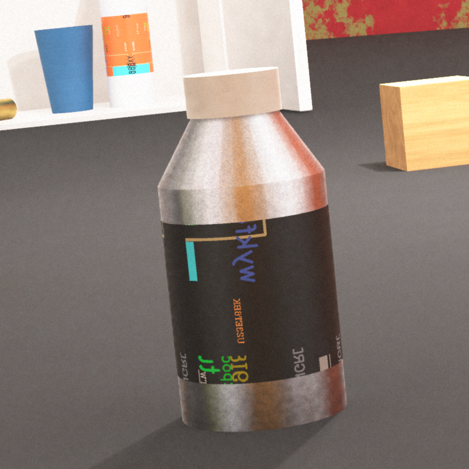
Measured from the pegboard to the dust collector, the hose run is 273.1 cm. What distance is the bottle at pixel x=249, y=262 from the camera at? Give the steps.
Physical size ≈ 5.2 cm
Endpoints: (164, 258), (331, 241)
Size in pixels = sqrt((331 - 164)^2 + (258 - 241)^2) = 168 px
Focal length ≈ 1850 px
Depth = focal length * physical size / size in pixels = 1850 * 5.2 / 168 = 57.3 cm
